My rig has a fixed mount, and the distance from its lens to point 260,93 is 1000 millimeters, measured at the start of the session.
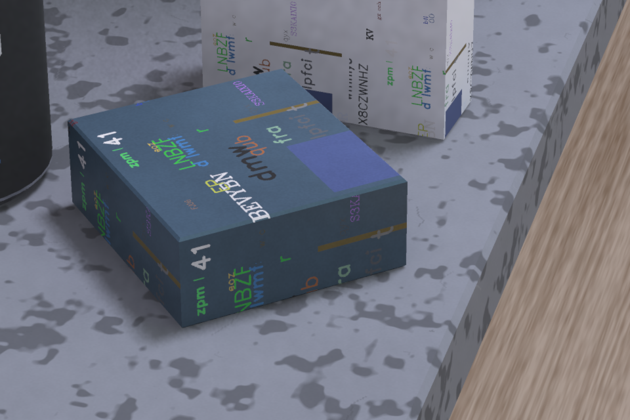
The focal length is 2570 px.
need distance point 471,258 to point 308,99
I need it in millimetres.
92 millimeters

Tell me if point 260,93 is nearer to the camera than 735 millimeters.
no

